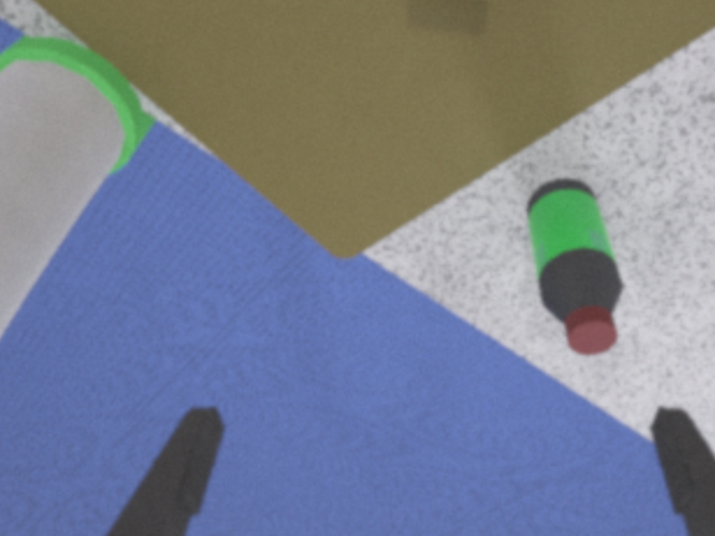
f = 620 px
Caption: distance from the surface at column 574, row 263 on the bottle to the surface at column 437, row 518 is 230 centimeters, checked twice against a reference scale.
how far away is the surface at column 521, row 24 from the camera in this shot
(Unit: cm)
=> approximately 38.6 centimeters
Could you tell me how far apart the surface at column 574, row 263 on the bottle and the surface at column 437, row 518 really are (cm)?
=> 230 centimeters
